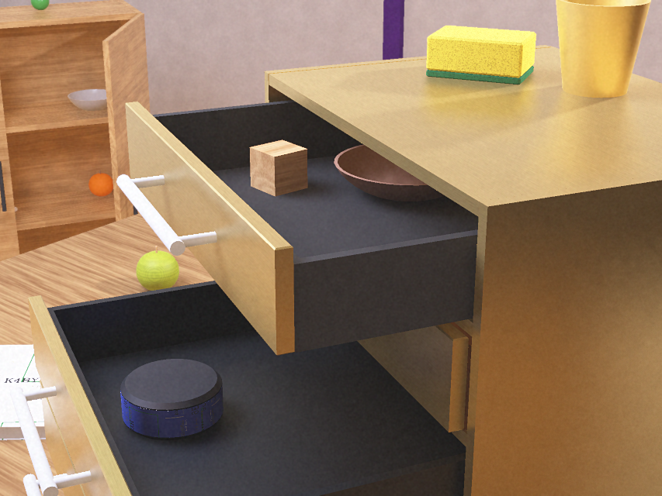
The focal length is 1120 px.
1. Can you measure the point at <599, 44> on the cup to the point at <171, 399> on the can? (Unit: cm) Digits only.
45.9
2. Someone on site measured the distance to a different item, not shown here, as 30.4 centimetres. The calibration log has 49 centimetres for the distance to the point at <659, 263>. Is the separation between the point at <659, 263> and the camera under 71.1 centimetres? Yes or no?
Yes
